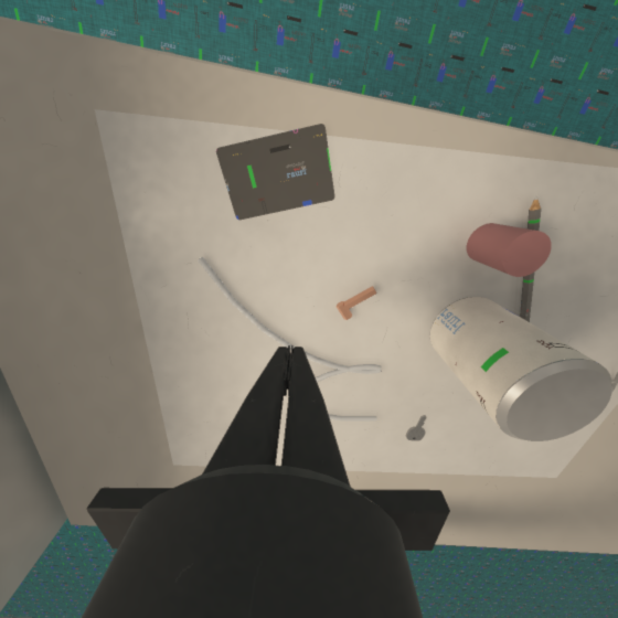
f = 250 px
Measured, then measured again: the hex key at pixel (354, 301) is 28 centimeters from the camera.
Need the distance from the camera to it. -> 28 centimeters
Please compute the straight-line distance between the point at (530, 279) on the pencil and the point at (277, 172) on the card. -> 29 centimeters
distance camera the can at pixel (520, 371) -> 19 centimeters
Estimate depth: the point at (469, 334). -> 24.4 centimeters
